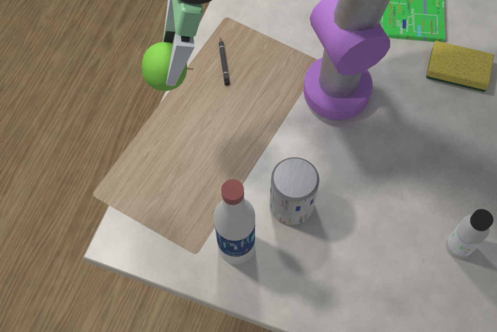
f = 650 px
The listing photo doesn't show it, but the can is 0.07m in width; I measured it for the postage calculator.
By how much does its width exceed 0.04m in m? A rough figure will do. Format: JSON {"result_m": 0.03}
